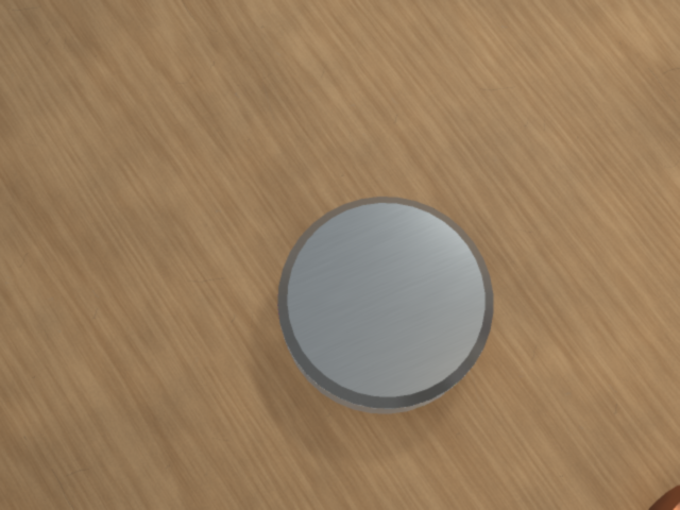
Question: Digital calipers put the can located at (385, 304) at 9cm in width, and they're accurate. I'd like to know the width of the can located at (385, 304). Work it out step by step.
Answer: Physical size ≈ 9.0 cm (as stated)
There's nothing to calculate: the width is 9.0 cm.
